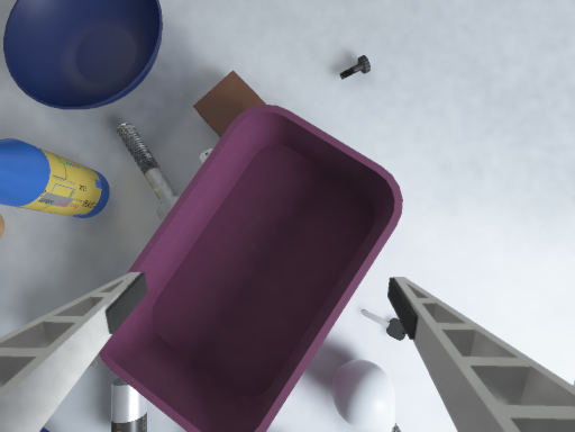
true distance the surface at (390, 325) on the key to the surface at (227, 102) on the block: 11.6 inches
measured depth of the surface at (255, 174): 14.3 inches
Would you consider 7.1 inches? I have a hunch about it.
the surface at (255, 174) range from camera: 14.3 inches
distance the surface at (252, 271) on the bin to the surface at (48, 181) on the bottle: 8.3 inches
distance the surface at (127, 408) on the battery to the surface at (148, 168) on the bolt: 9.6 inches
